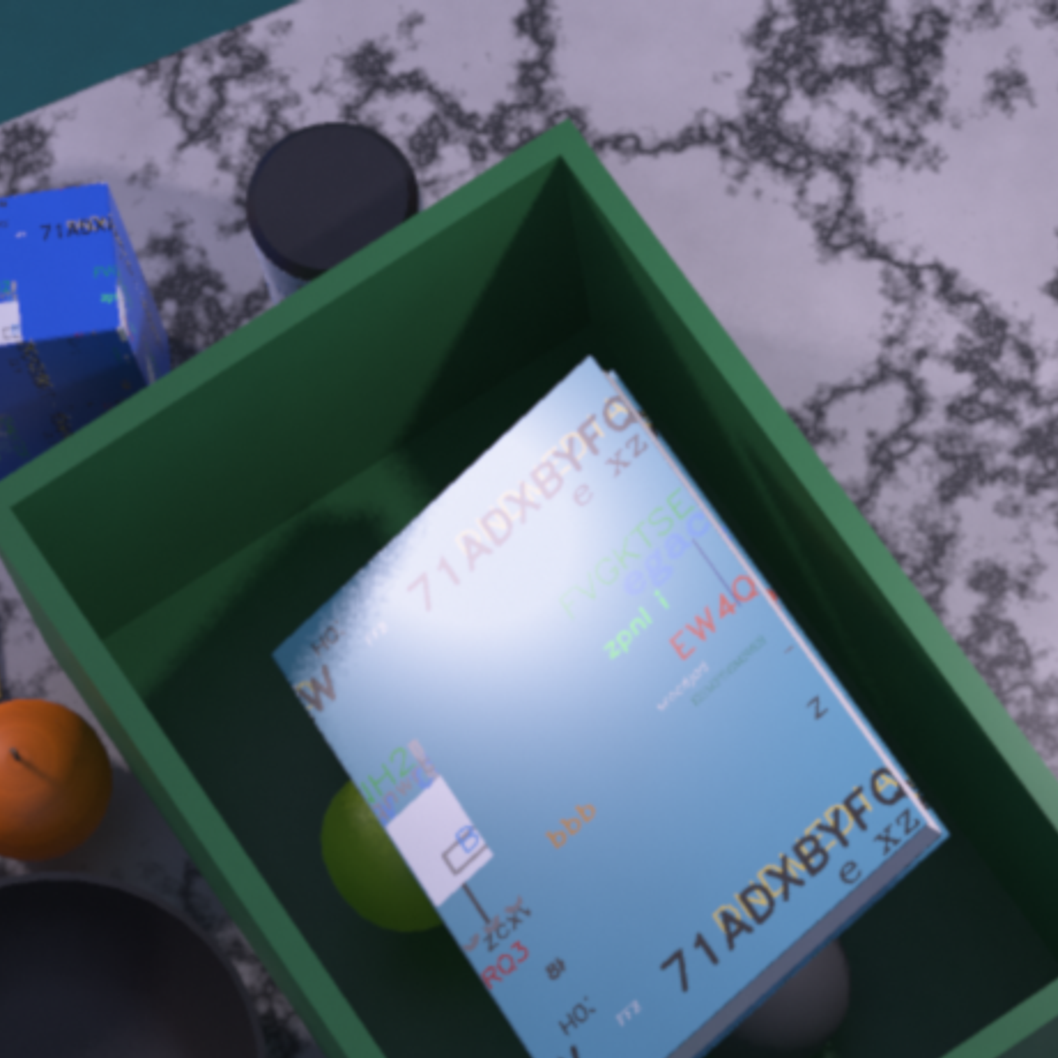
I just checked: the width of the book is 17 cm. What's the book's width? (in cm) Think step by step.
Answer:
Real span = 17.0 cm, as given
So the width is 17.0 cm.
